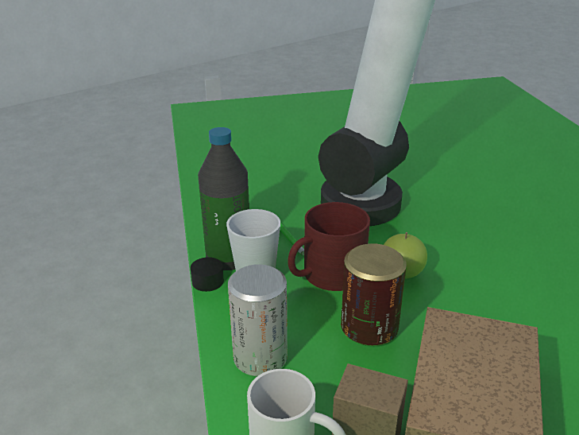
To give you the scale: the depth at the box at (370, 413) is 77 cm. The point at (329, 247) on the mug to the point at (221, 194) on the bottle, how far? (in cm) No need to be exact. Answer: 22 cm
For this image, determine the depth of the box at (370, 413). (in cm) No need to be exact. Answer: The depth is 77 cm.
